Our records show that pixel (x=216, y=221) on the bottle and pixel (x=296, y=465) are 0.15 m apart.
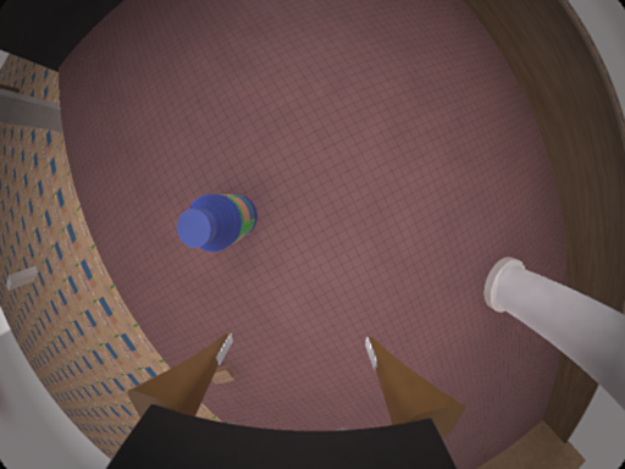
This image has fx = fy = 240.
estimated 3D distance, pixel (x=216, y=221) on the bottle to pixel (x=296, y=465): 0.15 m
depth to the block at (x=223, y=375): 0.261 m
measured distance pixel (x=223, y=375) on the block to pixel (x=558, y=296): 0.403 m
